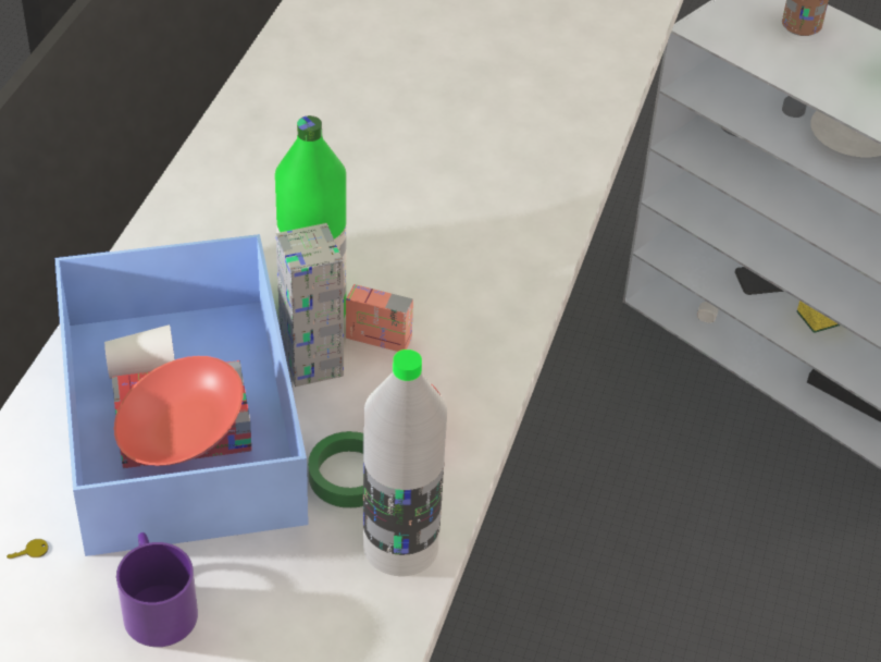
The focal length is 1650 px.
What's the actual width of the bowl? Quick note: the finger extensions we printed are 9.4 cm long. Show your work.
Distance ≈ 192.7 cm
Edges: (116, 442), (241, 380)
Size in the image = √((241 - 116)² + (442 - 380)²) = 140 px
Physical size = distance · size in the image / focal length = 192.7 · 140 / 1650 = 16.4 cm
